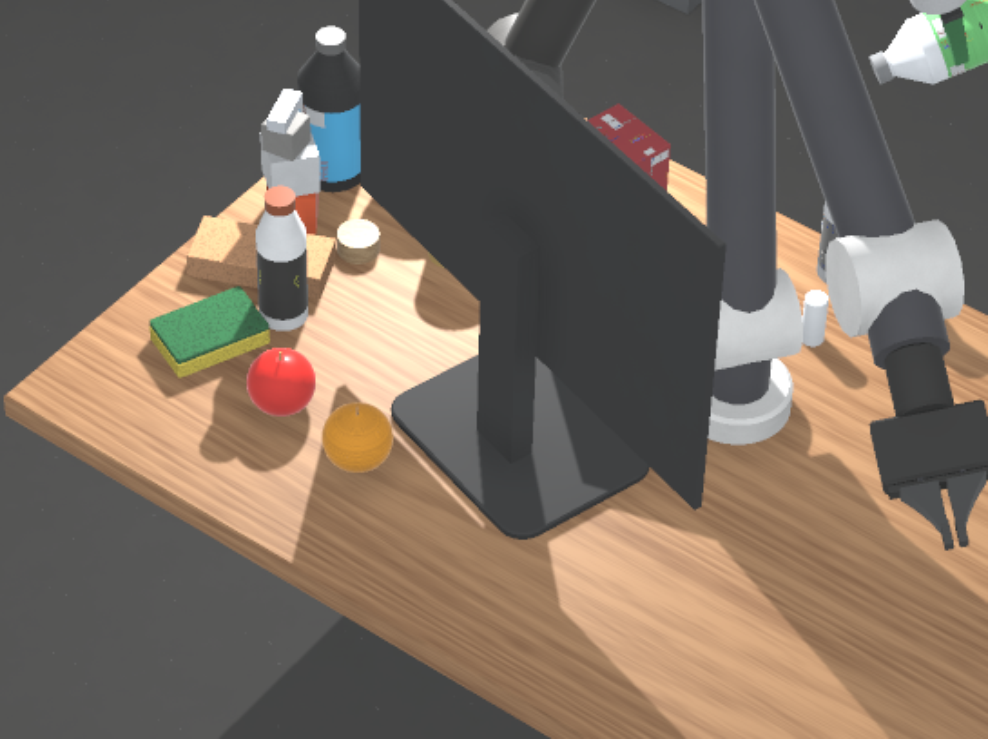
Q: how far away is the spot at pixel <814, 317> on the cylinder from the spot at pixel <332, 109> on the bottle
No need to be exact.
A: ~0.5 m
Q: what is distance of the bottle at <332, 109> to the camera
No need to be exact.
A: ~3.4 m
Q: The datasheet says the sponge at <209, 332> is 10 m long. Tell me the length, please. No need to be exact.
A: I think there's been a mix-up: it looks like 0.1 m, not 10 m.
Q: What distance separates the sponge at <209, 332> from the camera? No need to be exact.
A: ~3.3 m
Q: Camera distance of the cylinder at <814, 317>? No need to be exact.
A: ~3.3 m
